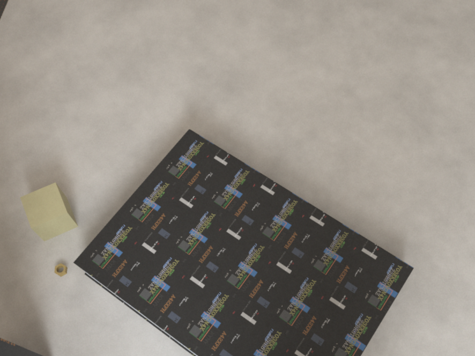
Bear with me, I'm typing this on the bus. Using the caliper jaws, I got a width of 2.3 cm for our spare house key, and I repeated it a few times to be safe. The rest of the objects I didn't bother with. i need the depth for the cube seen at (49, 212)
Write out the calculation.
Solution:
Physical size ≈ 3.6 cm
Opposite edges: (28, 220), (68, 203)
Apparent size = √((68 - 28)² + (220 - 203)²) = 43 px
Focal length ≈ 530 px
Depth = focal length × physical size / apparent size = 530 × 3.6 / 43 = 44.4 cm
